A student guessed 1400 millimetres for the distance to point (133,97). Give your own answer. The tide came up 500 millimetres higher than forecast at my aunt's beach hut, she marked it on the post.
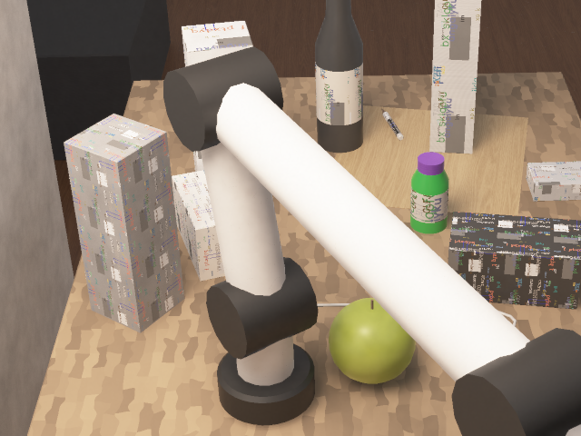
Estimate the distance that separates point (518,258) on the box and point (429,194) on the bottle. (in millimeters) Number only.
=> 157
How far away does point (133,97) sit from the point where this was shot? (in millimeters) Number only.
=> 1625
